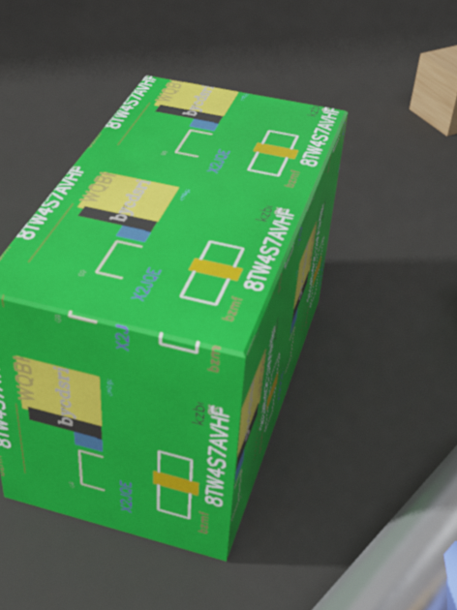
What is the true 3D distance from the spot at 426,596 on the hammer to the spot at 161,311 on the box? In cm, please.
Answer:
9.3
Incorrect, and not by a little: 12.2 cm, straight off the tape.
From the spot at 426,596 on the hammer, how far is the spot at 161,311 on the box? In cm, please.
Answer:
12.2
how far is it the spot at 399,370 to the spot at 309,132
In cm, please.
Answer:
11.6
